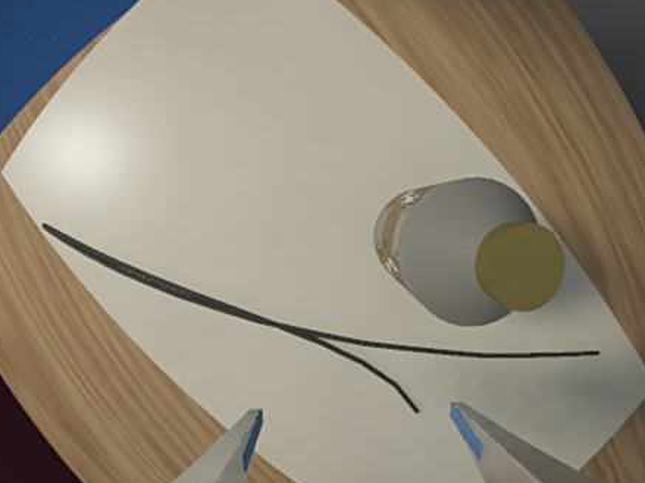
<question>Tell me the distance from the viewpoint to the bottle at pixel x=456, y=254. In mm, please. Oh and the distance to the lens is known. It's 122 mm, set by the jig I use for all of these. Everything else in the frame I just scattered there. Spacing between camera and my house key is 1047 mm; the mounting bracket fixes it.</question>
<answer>122</answer>
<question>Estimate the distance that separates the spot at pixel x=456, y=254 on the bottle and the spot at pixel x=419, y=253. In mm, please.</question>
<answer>16</answer>
